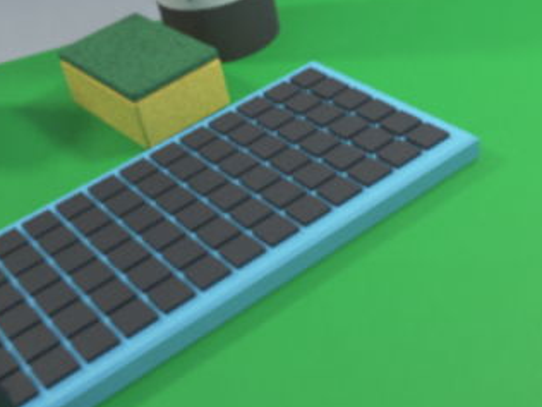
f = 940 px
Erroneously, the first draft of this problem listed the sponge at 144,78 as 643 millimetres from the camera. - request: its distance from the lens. 520 millimetres
